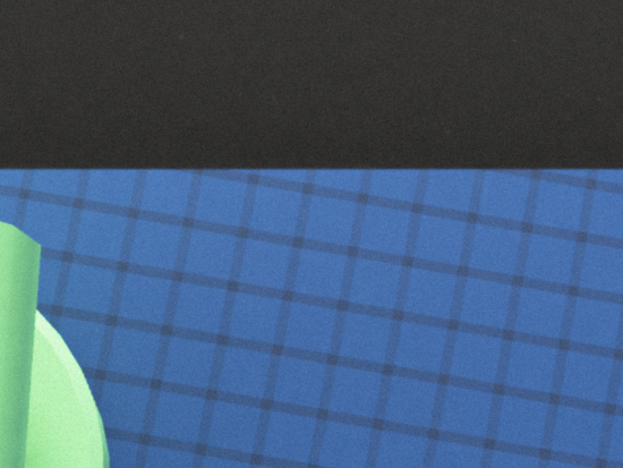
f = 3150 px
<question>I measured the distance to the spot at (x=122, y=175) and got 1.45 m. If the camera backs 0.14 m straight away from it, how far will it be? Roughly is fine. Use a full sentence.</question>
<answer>It works out to 1.59 m.</answer>
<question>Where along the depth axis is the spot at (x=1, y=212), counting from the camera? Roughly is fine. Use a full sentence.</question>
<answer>Measured from the camera, the spot at (x=1, y=212) is 1.45 m away.</answer>
